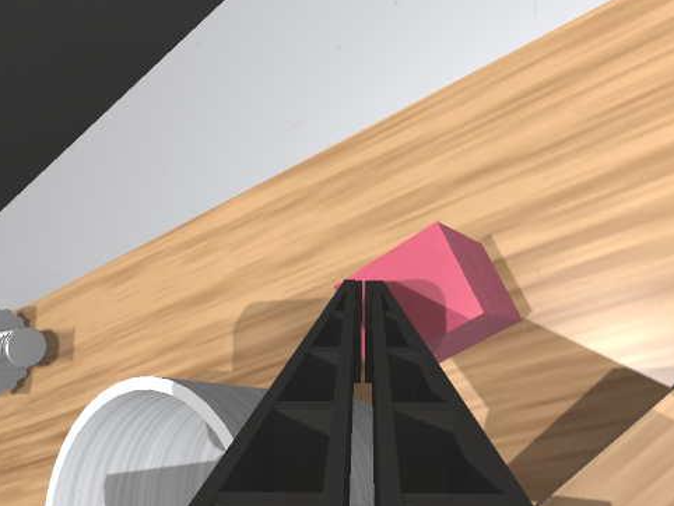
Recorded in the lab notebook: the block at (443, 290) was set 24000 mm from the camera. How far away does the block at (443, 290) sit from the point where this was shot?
Roughly 145 mm. The 24000 mm figure must have the wrong number or unit.
